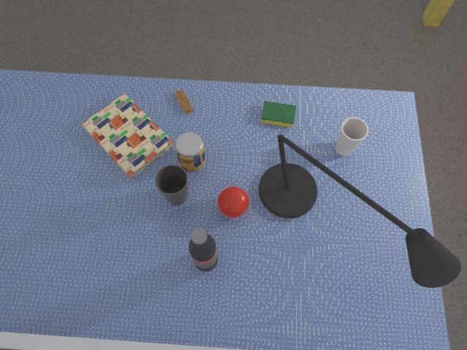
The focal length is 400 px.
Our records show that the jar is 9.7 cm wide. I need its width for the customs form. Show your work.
Actual size = 9.7 cm (from the question)
So the width is 9.7 cm.
